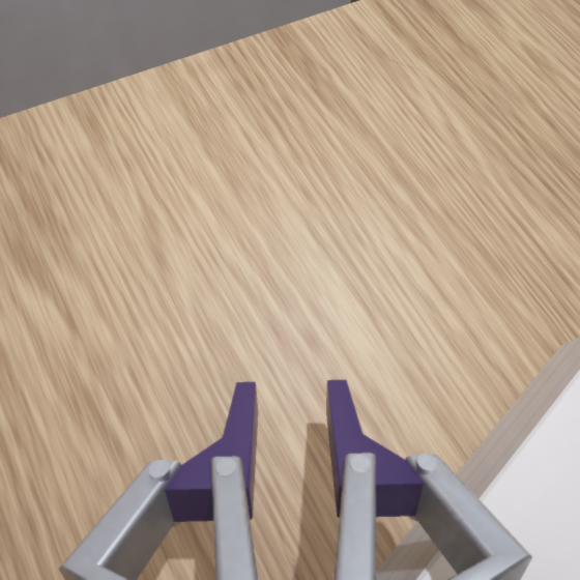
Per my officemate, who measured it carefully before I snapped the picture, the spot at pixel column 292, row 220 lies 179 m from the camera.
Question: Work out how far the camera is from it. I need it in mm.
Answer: It looks closer to 179 millimetres, so I'd double-check that 179 m.

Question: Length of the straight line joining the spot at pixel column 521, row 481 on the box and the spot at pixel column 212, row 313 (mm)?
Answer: Approximately 104 millimetres.

